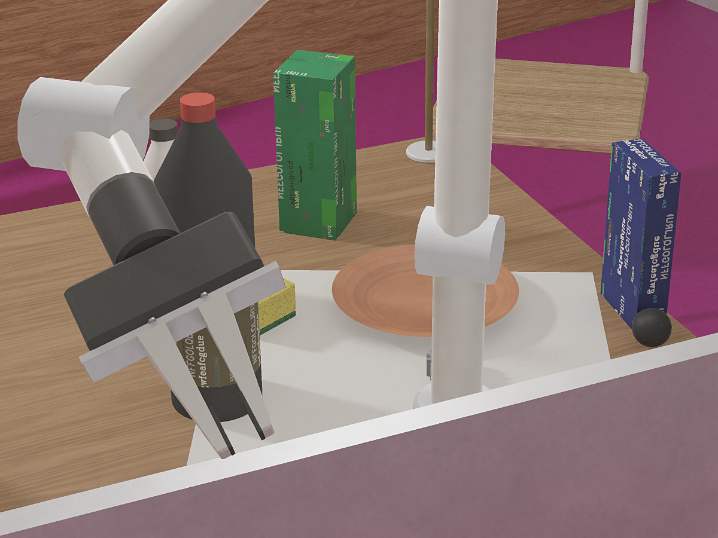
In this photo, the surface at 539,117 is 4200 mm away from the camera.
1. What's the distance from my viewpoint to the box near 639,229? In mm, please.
Approx. 2007 mm.
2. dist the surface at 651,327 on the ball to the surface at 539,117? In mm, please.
Approx. 2251 mm.
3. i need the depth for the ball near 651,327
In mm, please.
Approx. 2007 mm.
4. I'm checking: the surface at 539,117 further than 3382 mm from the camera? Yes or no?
Yes.
